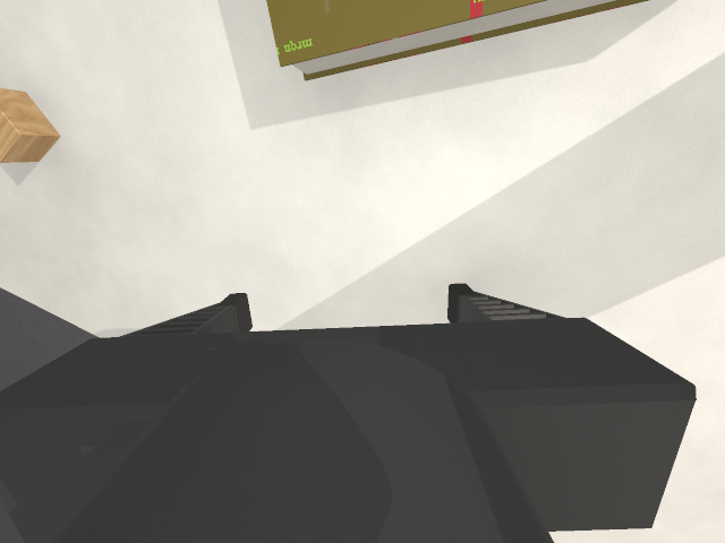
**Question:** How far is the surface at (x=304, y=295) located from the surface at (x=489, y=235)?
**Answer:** around 10cm

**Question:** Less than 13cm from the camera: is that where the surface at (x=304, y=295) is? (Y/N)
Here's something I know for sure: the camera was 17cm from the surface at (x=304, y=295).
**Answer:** N

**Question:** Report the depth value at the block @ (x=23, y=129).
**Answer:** around 15cm

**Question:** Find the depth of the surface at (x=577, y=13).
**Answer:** around 10cm

